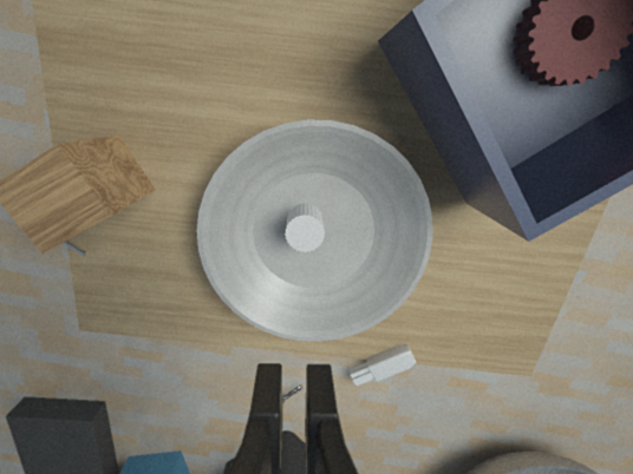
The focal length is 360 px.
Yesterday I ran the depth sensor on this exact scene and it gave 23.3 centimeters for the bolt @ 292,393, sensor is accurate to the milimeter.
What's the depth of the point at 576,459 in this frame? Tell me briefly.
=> It's 26.4 centimeters away.
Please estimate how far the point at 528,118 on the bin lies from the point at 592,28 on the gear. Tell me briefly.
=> I get 3.8 centimeters.
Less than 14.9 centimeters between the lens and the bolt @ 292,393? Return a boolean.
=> false
